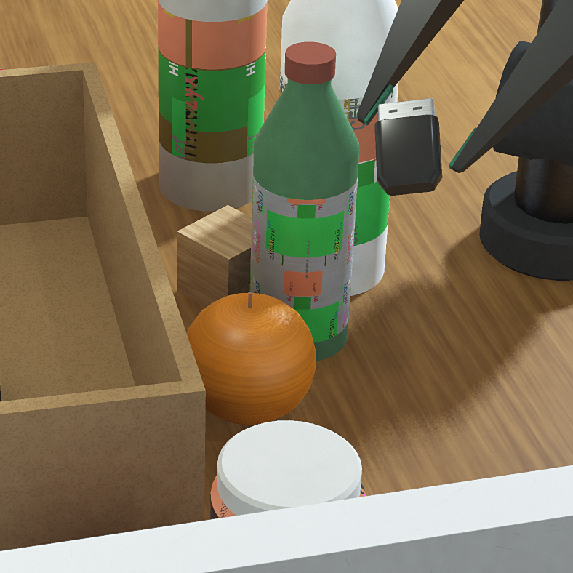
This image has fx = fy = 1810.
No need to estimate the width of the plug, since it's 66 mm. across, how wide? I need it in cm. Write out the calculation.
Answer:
Real size ≈ 6.6 cm, as given
There's nothing to calculate: the width is 6.6 cm.
